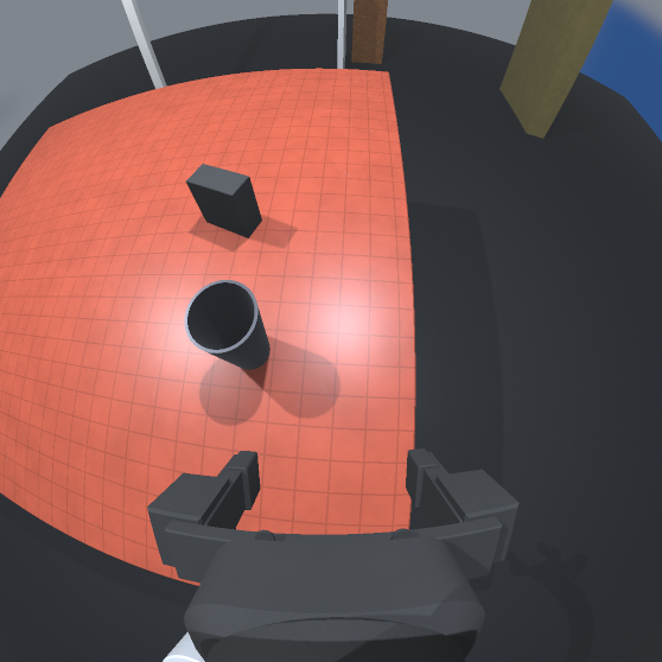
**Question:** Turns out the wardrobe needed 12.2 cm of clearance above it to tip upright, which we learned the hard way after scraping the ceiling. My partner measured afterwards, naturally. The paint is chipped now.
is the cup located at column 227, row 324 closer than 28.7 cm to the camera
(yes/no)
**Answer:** No.

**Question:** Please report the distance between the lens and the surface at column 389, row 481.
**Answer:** Approx. 32.6 cm.

